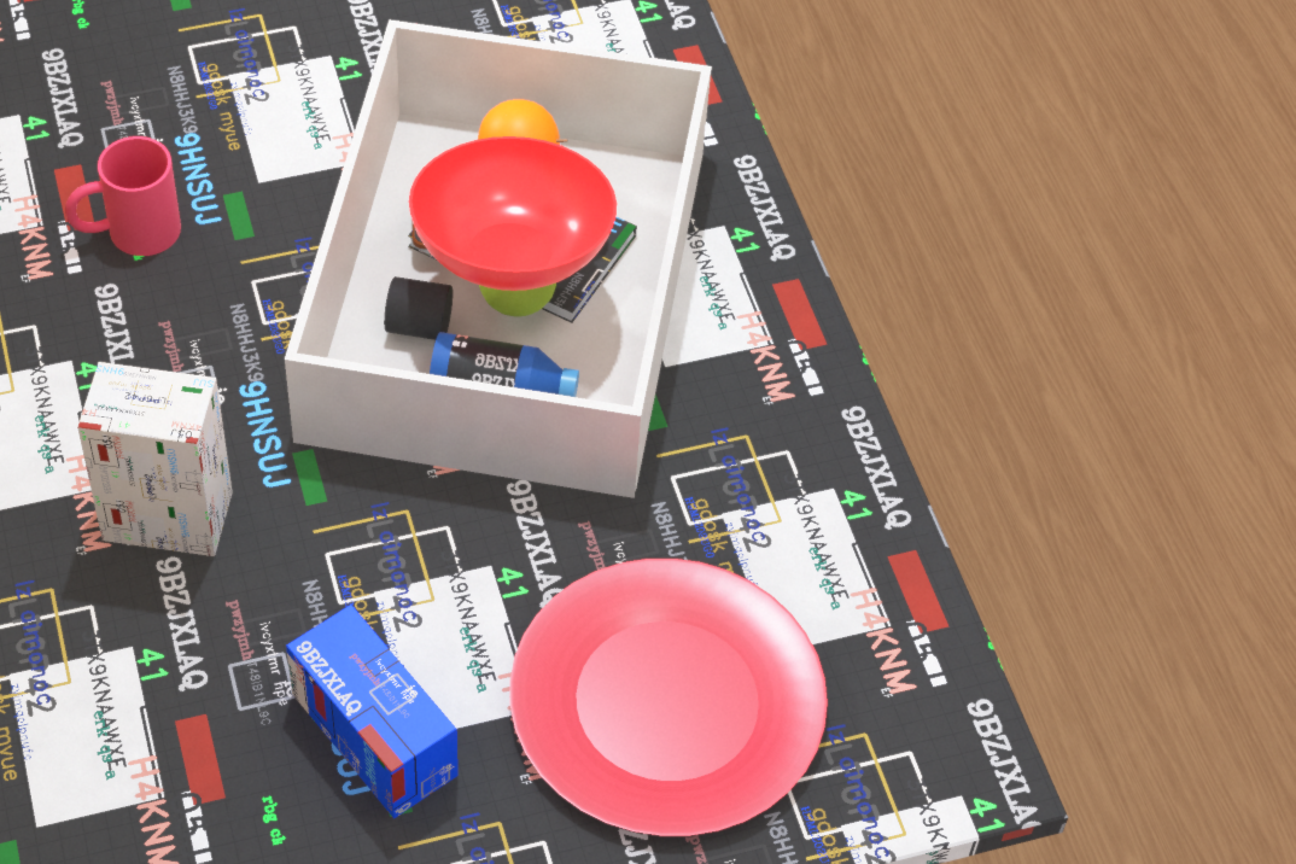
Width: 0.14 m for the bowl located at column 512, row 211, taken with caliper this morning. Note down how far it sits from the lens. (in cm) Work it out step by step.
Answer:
Actual size ≈ 14.0 cm (your figure)
Opposite edges: (410, 213), (616, 213)
Size in pixels = 616 - 410 = 206 px
Focal length ≈ 2590 px
Depth = focal length * actual size / size in pixels = 2590 * 14.0 / 206 = 176.0 cm
